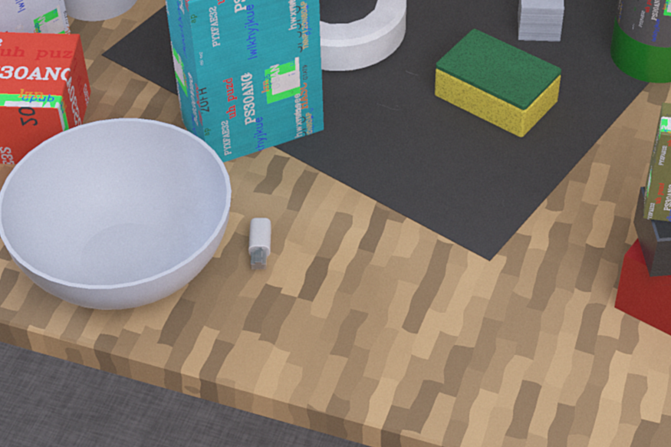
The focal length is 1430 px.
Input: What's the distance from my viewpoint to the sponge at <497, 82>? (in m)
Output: about 1.166 metres
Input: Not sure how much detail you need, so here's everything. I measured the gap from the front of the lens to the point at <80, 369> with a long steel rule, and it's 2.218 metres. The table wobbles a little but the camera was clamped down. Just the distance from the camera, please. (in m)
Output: 2.218 metres
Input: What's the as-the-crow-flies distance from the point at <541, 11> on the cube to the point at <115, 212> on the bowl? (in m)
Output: about 0.411 metres
